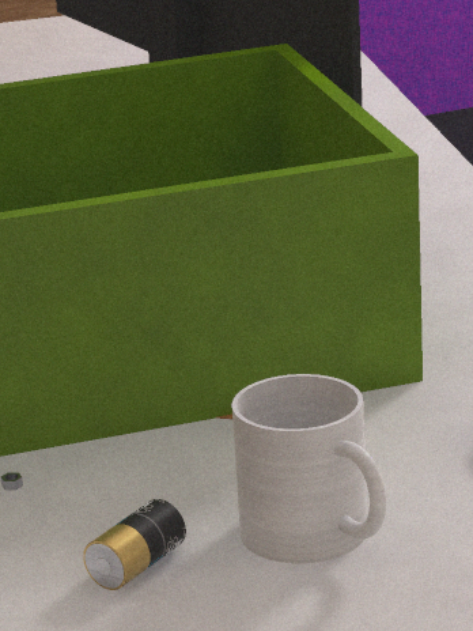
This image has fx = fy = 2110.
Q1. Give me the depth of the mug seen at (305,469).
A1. Approx. 1.26 meters.

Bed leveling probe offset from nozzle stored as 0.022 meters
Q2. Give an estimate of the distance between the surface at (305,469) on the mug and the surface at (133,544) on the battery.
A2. Approx. 0.11 meters.

